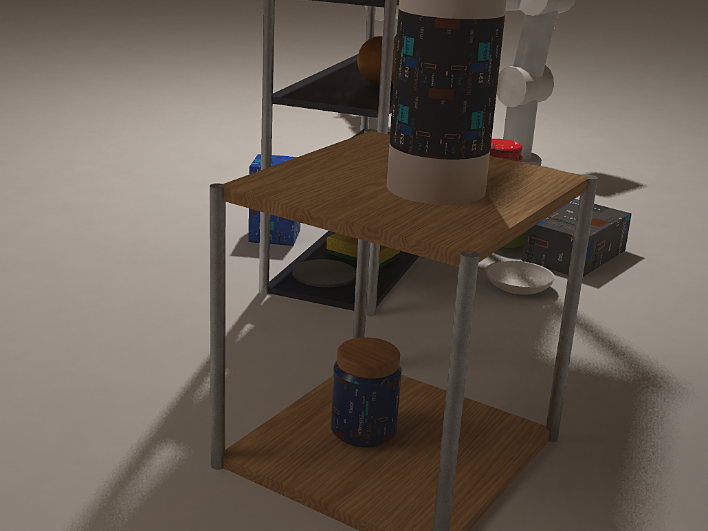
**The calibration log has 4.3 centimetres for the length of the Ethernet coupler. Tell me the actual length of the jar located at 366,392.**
The longest visible dimension of the jar located at 366,392 is 10.8 centimetres.

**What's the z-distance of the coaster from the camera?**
The camera is separated from the coaster by 138.3 centimetres.

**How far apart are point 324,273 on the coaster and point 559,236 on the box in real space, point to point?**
The segment joining point 324,273 on the coaster and point 559,236 on the box has a length of 35.6 centimetres.

